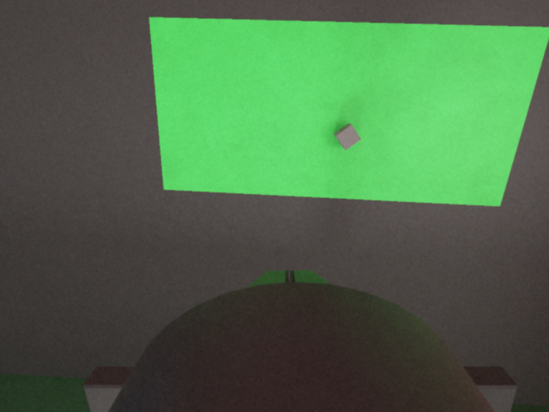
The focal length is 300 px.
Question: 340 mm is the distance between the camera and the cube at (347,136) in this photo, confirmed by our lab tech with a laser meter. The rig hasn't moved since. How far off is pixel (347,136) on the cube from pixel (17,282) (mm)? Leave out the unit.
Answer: 531

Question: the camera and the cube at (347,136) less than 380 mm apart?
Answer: Yes

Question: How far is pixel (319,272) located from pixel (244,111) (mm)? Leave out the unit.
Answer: 240

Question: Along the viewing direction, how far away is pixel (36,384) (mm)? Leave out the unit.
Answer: 528

